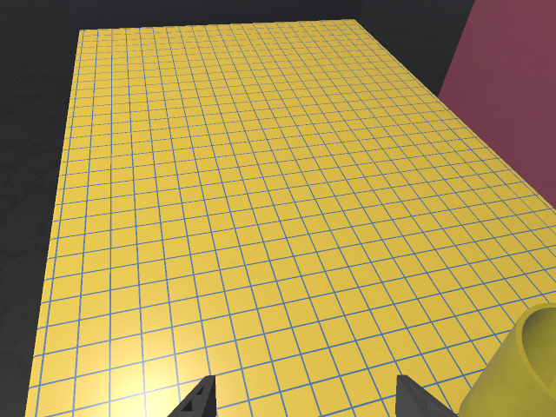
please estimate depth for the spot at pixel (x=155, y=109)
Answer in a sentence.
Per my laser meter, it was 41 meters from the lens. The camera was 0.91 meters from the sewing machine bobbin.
It looks closer to 0.54 meters, so I'd double-check that 41 meters.

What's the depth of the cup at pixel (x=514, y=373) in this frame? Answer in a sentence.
The camera is 0.213 meters from the cup at pixel (x=514, y=373).

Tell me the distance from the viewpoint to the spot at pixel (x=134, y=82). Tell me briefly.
About 0.586 meters from the camera.

